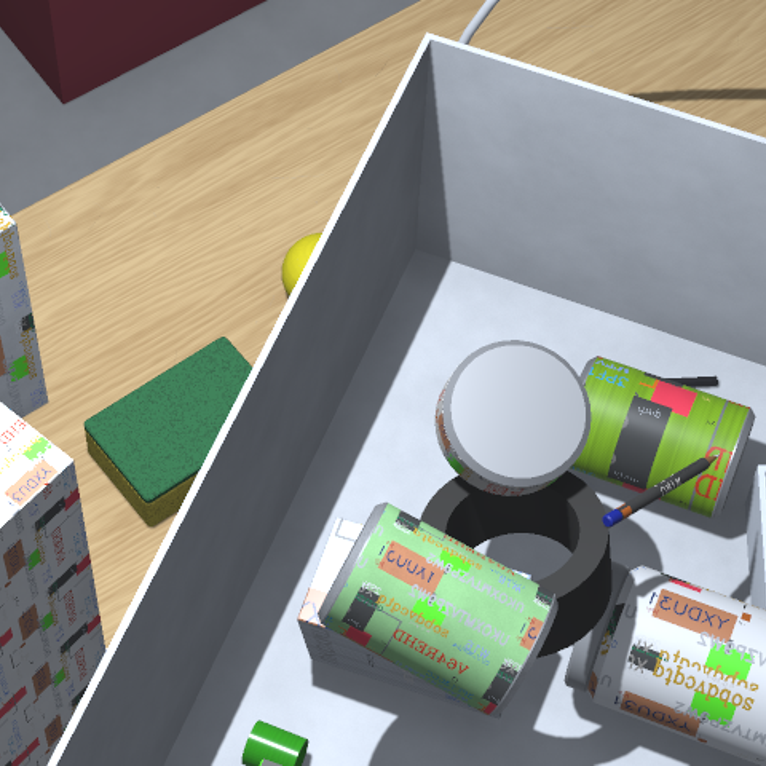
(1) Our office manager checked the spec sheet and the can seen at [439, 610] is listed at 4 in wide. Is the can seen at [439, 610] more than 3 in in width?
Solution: Yes
